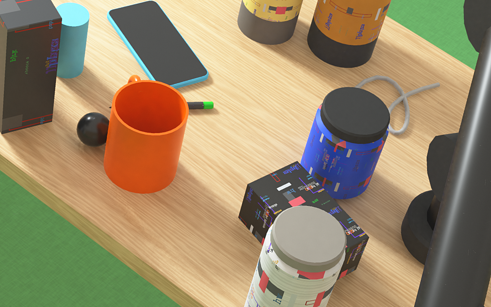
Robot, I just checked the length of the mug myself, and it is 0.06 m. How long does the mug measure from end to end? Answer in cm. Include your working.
True size = 6.0 cm (from the question)
Answer: 6.0 cm
